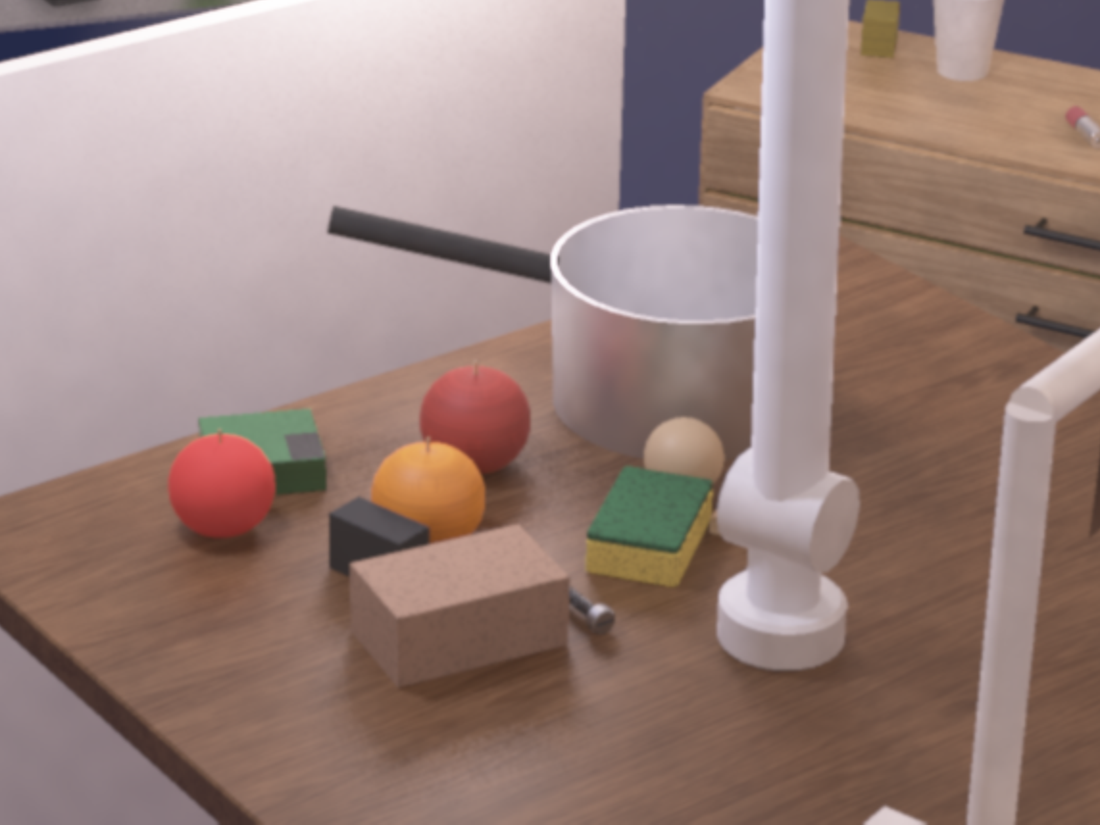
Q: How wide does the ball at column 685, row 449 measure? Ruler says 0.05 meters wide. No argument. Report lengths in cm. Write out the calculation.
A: Real size ≈ 5.0 cm, as given
There's nothing to calculate: the width is 5.0 cm.
